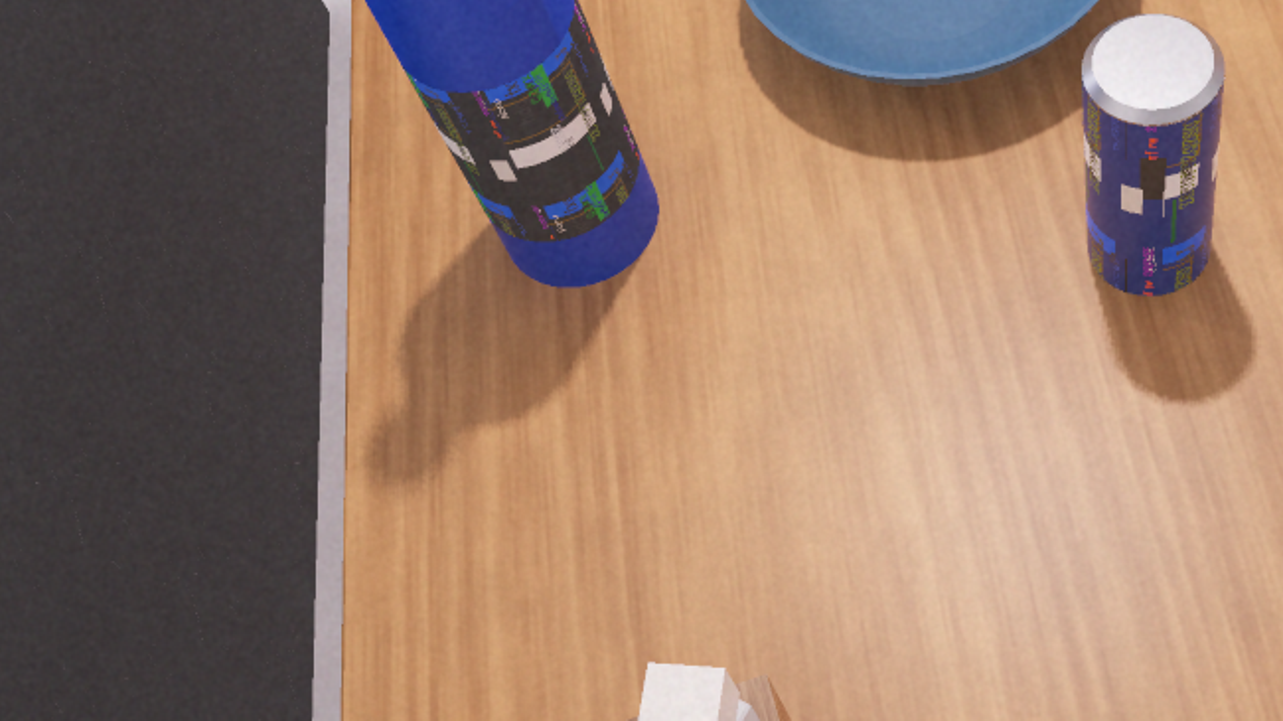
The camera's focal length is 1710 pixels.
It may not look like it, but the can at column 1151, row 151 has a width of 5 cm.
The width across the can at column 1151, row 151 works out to 5 cm.
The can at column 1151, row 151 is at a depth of 63.9 cm.
